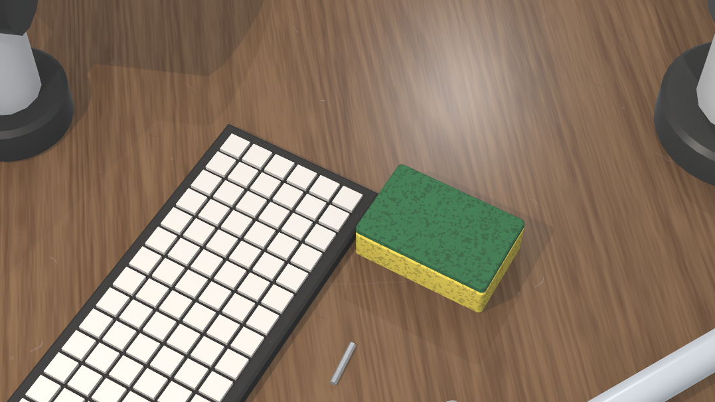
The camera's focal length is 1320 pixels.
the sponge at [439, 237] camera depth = 90.4cm
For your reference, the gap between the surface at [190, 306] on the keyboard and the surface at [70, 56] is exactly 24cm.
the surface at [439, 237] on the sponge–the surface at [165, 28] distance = 28.2cm
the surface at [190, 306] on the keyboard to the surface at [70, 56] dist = 24cm
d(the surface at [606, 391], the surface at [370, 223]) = 18cm
